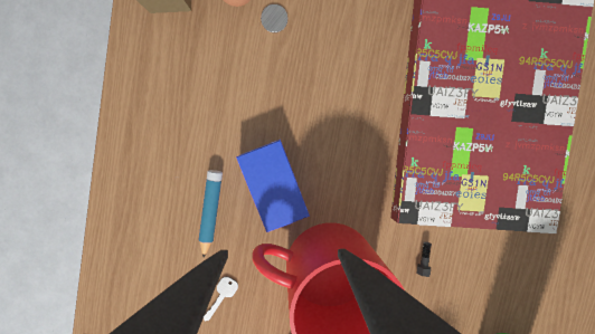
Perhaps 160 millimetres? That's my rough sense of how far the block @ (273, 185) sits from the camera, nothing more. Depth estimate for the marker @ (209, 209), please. approx. 304 millimetres
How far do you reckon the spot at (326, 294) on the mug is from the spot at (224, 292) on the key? approx. 102 millimetres
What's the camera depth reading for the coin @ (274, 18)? approx. 301 millimetres
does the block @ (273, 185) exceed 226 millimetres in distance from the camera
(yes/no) yes
